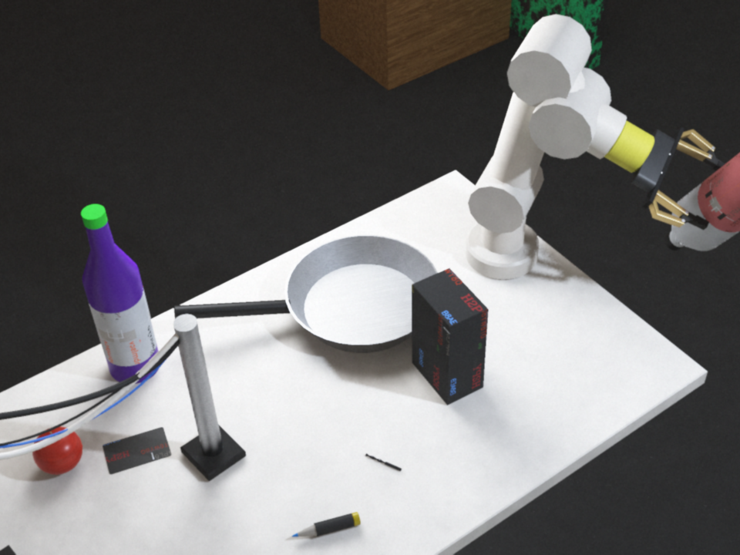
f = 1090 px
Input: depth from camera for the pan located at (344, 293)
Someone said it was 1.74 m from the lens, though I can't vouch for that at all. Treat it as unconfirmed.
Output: 1.72 m
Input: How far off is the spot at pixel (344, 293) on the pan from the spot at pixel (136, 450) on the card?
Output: 0.41 m
